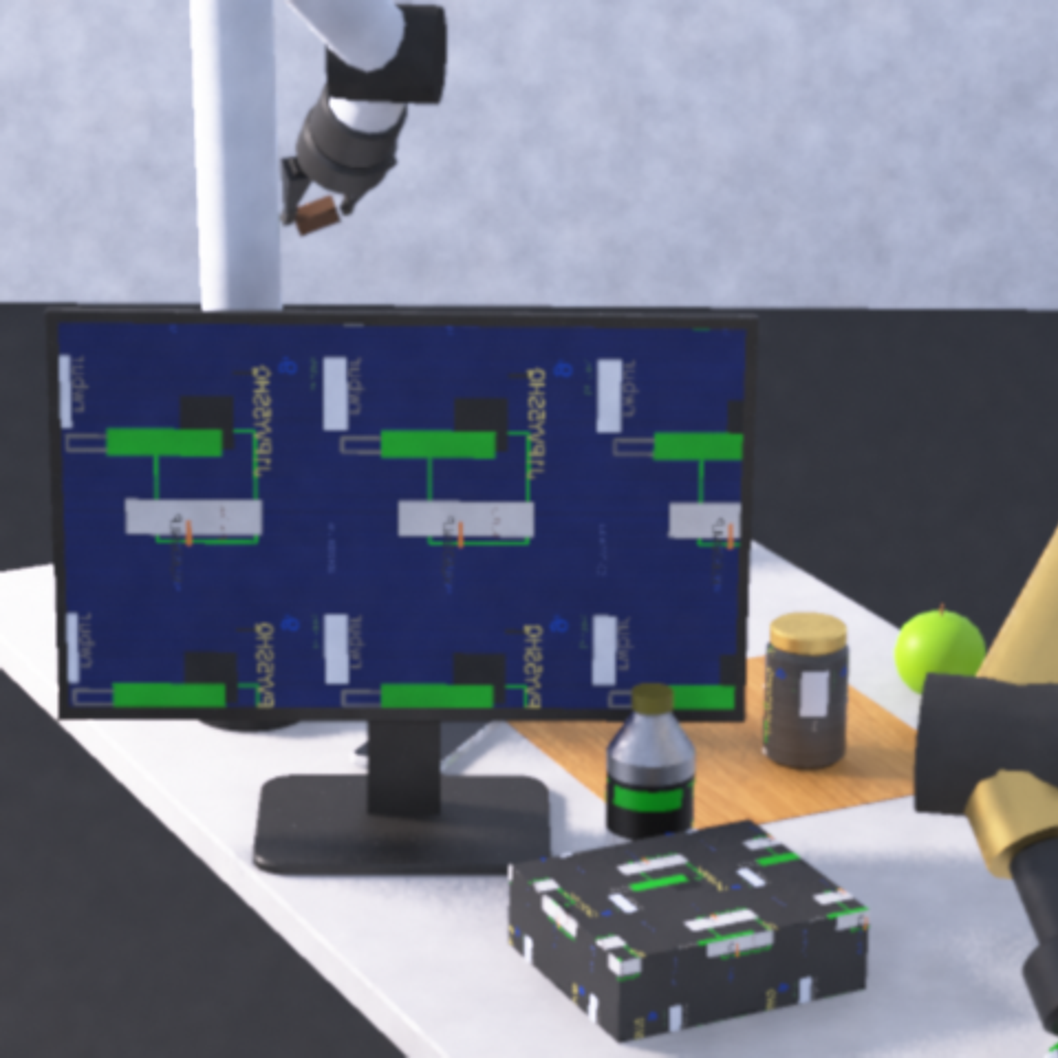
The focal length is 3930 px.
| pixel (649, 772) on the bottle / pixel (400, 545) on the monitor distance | 0.25 metres |
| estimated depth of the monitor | 2.87 metres |
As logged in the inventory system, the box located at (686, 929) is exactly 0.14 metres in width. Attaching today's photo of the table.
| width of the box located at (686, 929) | 0.14 metres |
